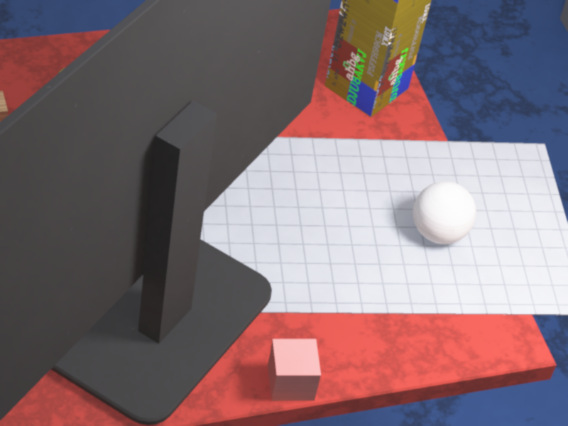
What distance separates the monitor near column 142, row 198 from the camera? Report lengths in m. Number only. 1.3
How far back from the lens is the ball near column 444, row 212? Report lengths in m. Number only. 1.55
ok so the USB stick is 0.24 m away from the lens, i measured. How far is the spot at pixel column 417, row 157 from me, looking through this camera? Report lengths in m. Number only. 1.68
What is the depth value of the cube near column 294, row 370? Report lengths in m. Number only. 1.41
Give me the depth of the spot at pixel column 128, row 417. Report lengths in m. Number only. 1.4
